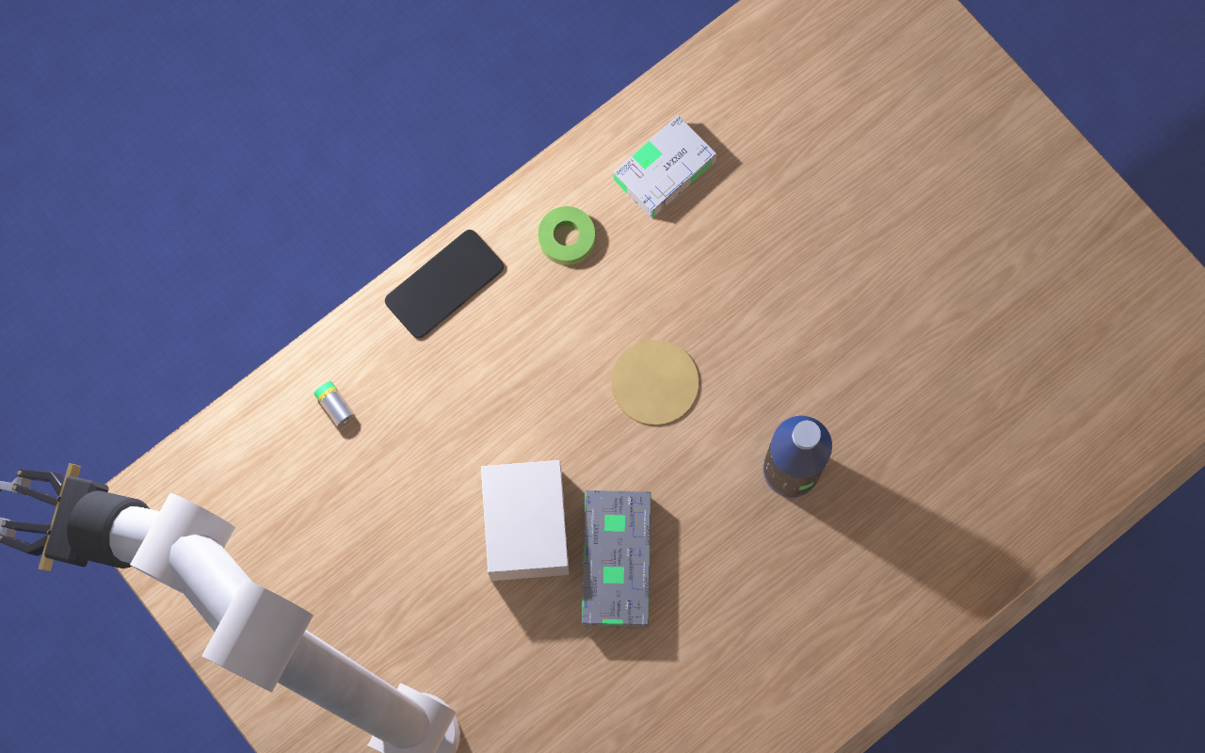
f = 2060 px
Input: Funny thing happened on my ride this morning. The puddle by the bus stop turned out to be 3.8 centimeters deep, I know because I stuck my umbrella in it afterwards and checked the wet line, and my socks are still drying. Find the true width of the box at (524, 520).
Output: 9 centimeters
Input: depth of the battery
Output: 244 centimeters
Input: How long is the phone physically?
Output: 14 centimeters
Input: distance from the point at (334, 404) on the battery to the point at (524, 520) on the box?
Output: 27 centimeters
